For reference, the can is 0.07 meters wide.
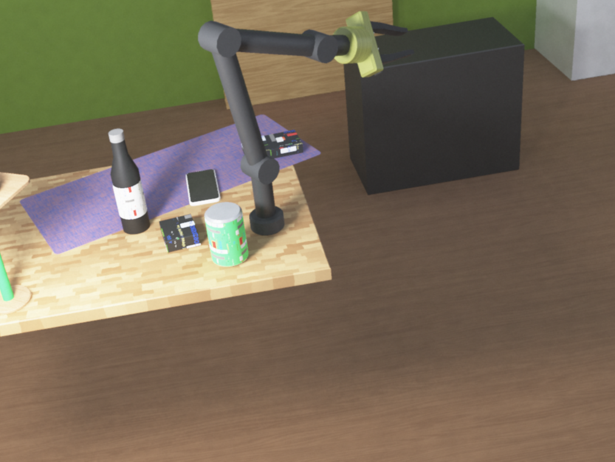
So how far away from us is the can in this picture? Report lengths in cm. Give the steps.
Actual size: about 7.0 cm (given)
Edge pixels: (208, 237), (245, 231)
Size in pixels = sqrt((245 - 208)^2 + (237 - 231)^2) = 37 px
Focal length: about 880 px
Distance from the camera = focal length * actual size / size in pixels = 880 * 7.0 / 37 = 166.5 cm
